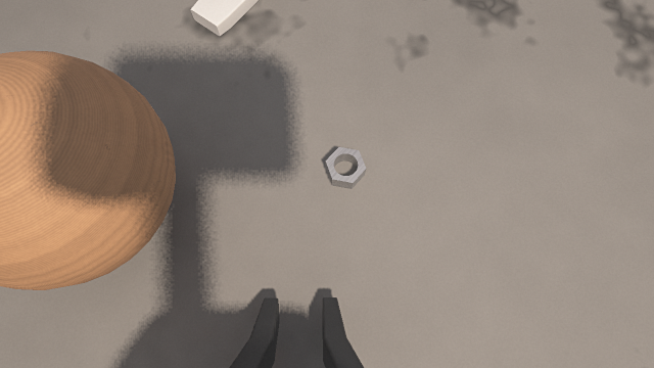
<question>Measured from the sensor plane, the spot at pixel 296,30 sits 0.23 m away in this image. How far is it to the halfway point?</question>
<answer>0.115 m</answer>
